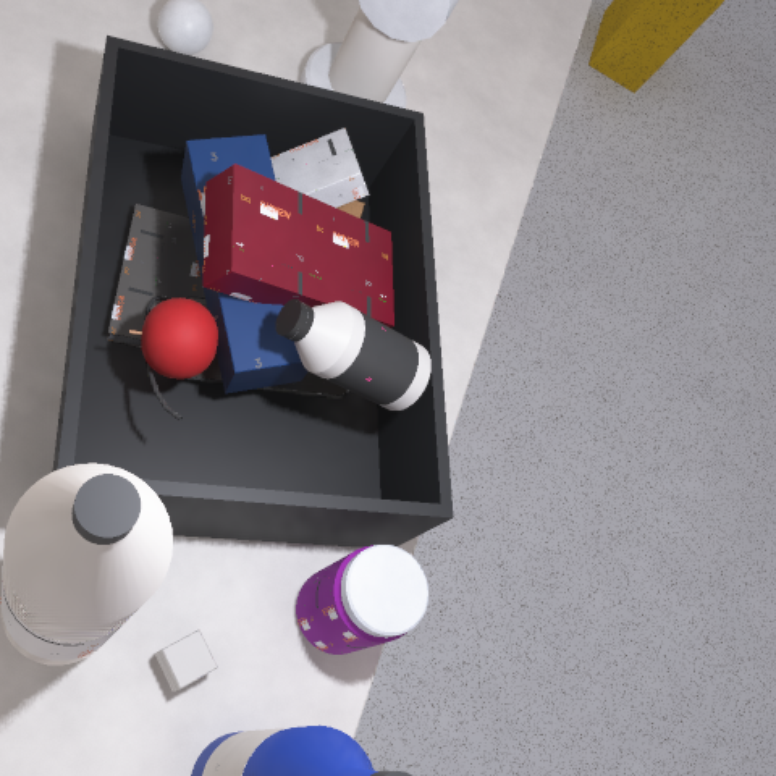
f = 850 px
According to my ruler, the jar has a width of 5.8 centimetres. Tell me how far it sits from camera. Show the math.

Real size = 5.8 cm (from the question)
Endpoints: (341, 559), (382, 642)
Size in the image = √((382 - 341)² + (642 - 559)²) = 93 px
Distance from the camera = focal length × real size / size in the image = 850 × 5.8 / 93 = 53.0 cm
